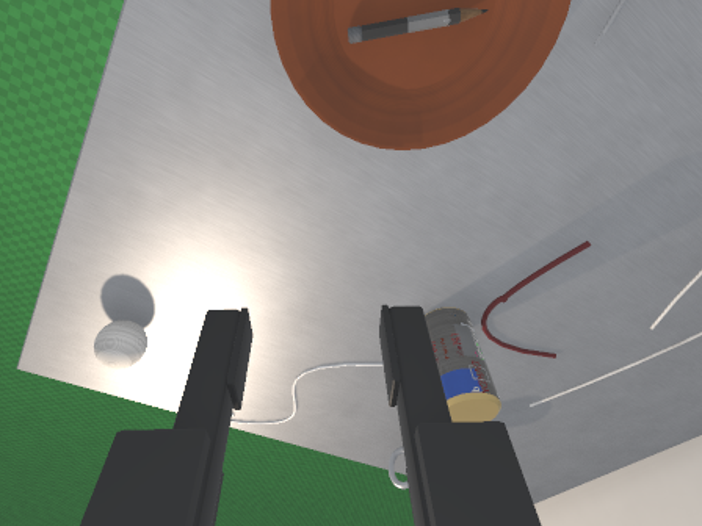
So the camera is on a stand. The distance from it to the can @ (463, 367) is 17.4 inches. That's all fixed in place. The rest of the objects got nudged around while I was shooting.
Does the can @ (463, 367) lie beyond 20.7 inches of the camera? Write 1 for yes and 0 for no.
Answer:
0
